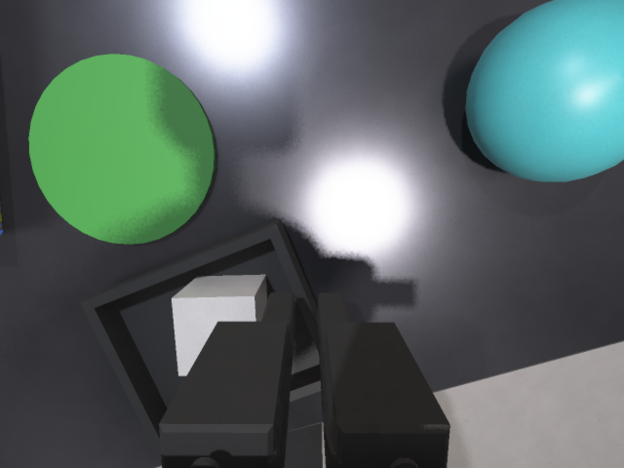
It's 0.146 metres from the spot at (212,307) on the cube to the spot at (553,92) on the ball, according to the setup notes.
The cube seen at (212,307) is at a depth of 0.161 metres.
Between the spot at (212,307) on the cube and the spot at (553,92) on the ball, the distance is 0.146 metres.
